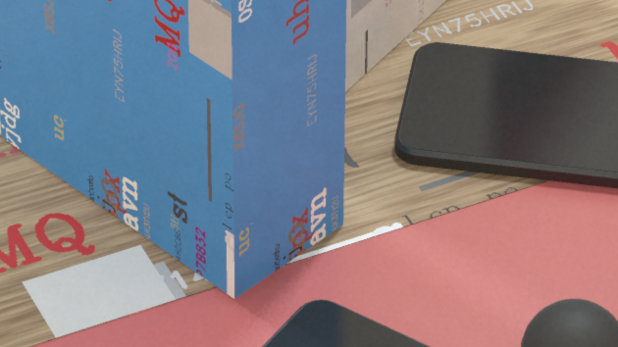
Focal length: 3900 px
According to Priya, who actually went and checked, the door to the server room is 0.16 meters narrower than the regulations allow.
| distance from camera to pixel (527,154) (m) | 1.5 |
